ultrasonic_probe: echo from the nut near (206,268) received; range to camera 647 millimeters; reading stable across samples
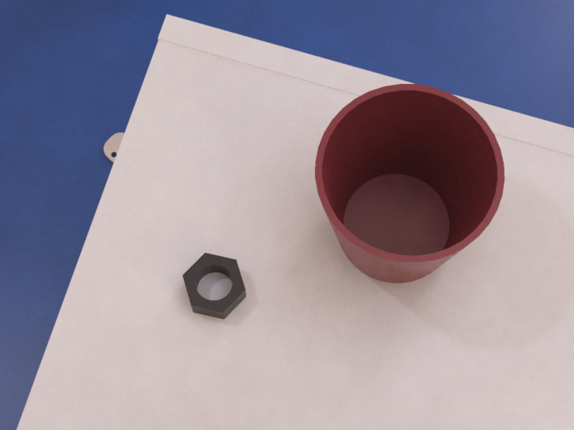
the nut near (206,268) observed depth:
647 millimeters
